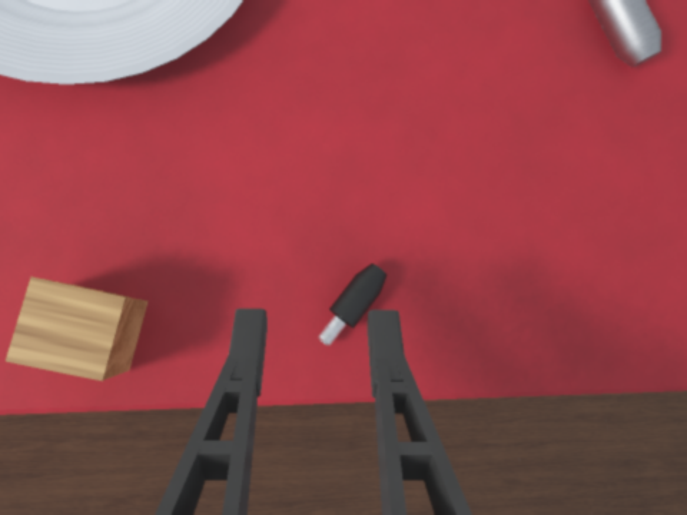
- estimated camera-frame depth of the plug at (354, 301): 0.193m.
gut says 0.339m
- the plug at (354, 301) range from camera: 0.193m.
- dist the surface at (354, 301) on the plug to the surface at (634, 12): 0.164m.
